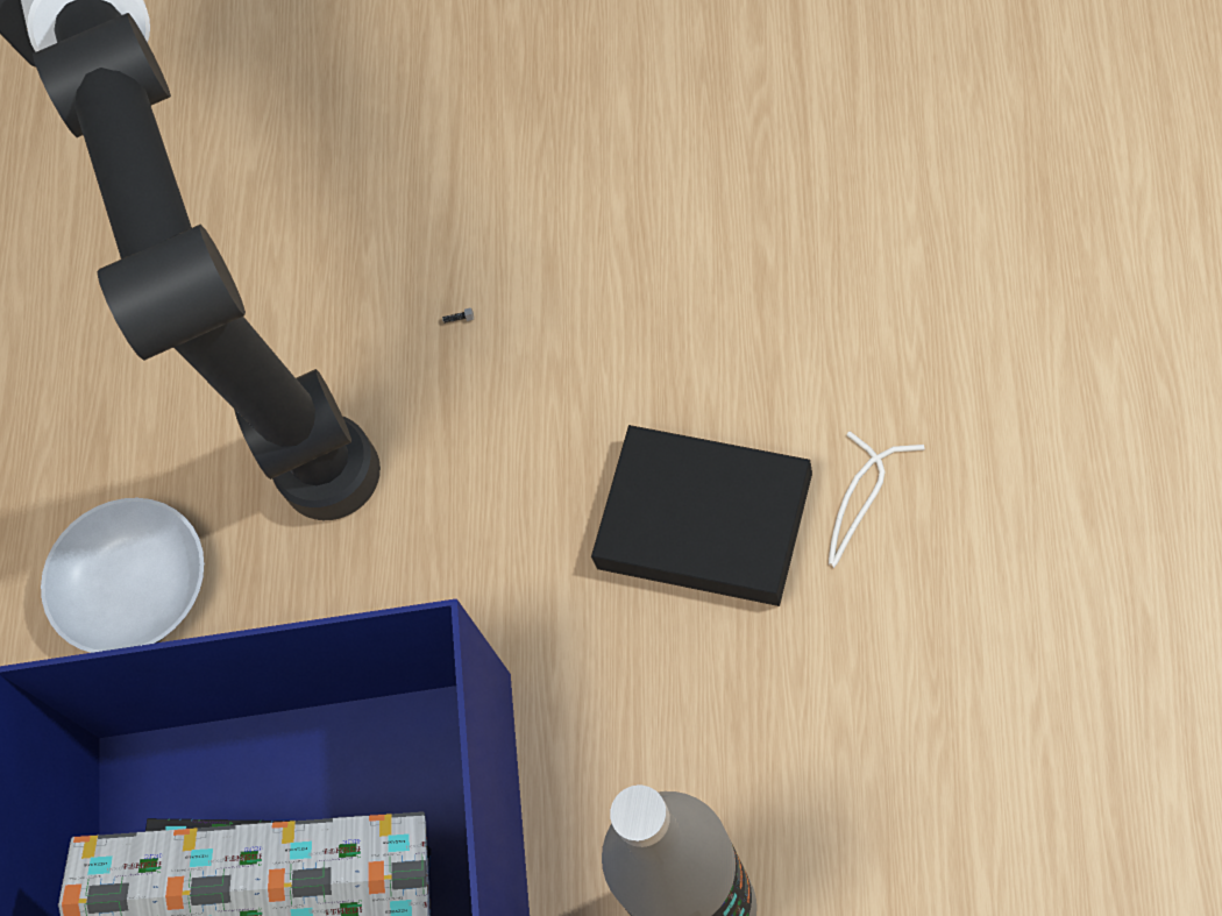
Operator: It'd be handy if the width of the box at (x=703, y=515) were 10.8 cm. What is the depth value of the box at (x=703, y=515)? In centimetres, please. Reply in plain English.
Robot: 142.5 cm.
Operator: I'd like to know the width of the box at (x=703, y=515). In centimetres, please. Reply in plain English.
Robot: My estimate is 13.9 cm.
